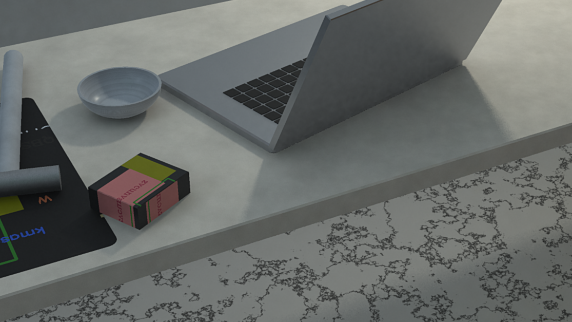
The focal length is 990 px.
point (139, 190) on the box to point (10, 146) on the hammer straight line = 18 centimeters.
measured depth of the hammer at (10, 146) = 109 centimeters.
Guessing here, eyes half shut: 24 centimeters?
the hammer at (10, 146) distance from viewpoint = 109 centimeters.
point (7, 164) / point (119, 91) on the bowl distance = 21 centimeters.
